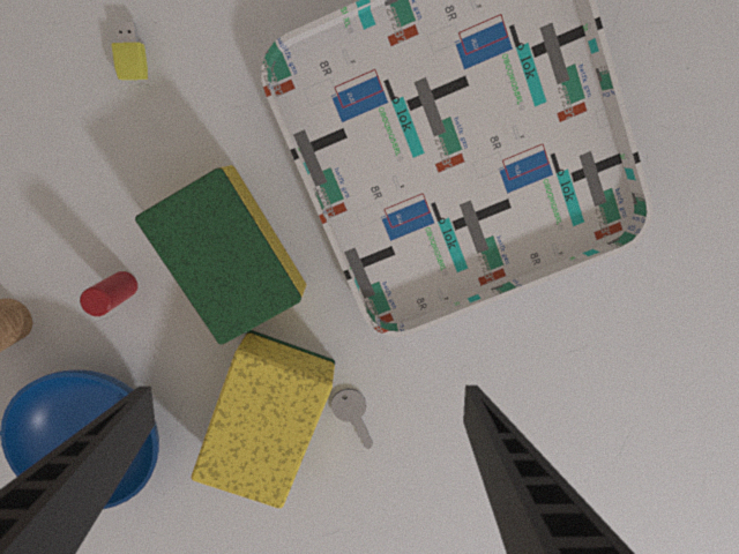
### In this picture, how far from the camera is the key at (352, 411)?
The camera sees the key at (352, 411) at a depth of 40.2 cm.

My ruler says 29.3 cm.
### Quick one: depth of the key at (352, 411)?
The z-distance from the camera to the key at (352, 411) is 29.3 cm.

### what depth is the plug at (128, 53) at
The plug at (128, 53) sits 24.2 cm from the camera.

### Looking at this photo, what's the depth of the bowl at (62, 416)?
The distance from the camera to the bowl at (62, 416) is 29.1 cm.

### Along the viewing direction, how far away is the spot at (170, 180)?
The depth of the spot at (170, 180) is 26.3 cm.

